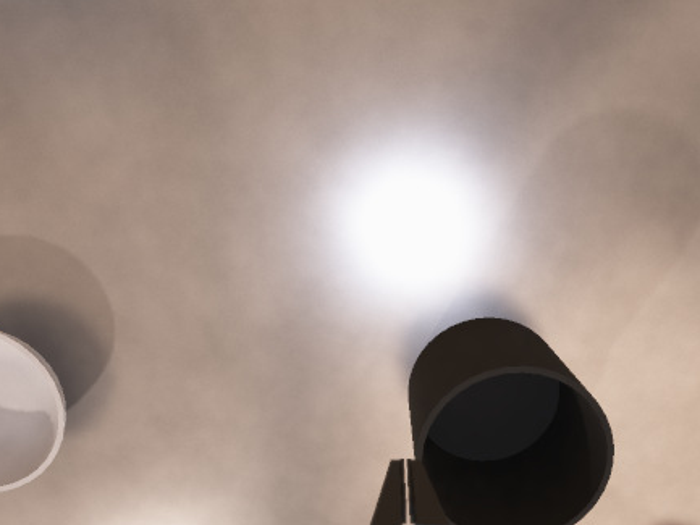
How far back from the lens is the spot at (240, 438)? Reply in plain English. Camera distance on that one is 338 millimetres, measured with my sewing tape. 338 millimetres from the camera.
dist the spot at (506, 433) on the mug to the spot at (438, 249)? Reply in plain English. 115 millimetres
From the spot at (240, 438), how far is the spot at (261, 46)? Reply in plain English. I get 214 millimetres.
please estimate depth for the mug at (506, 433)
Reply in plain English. That's 324 millimetres.
